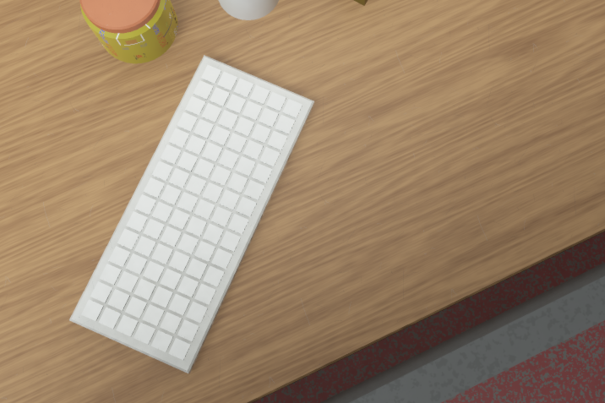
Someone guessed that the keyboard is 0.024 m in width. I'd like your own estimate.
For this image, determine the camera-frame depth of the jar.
Measured from the camera, the jar is 0.981 m away.
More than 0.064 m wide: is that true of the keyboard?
yes
